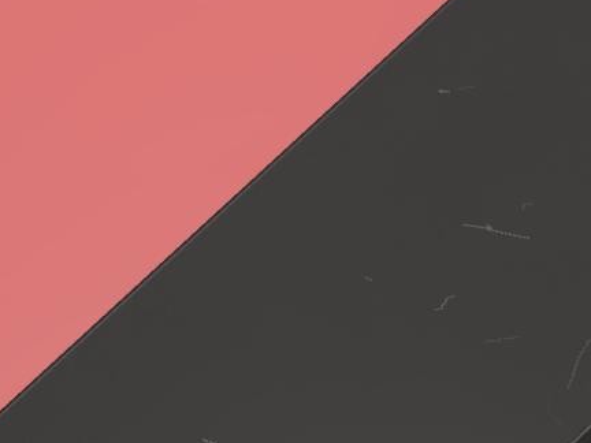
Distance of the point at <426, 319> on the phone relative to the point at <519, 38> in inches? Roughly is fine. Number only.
2

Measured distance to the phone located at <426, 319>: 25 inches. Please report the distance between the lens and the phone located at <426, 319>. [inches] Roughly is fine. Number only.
25

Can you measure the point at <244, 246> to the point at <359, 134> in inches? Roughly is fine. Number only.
1

